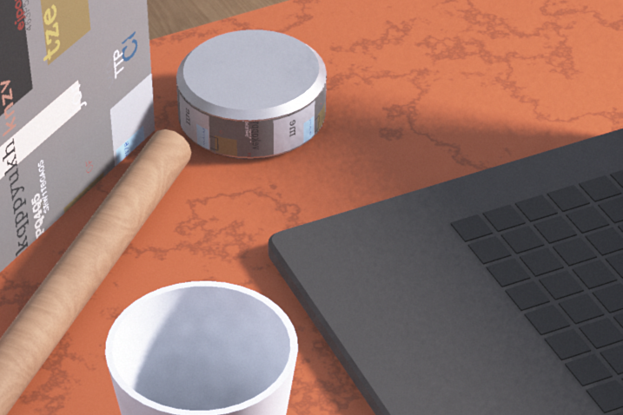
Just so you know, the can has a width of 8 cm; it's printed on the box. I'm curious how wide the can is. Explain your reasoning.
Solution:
Actual size = 8.0 cm (from the question)
There's nothing to calculate: the width is 8.0 cm.
